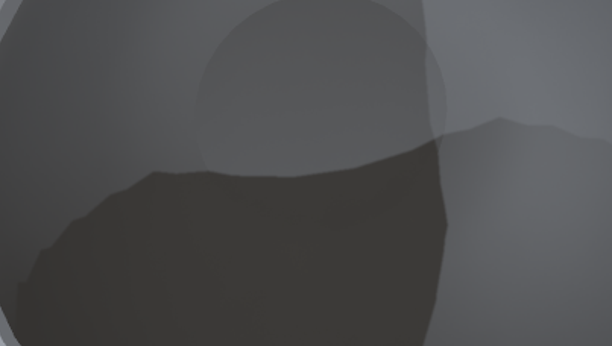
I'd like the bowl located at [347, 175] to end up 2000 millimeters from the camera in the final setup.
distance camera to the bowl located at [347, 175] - 316 millimeters
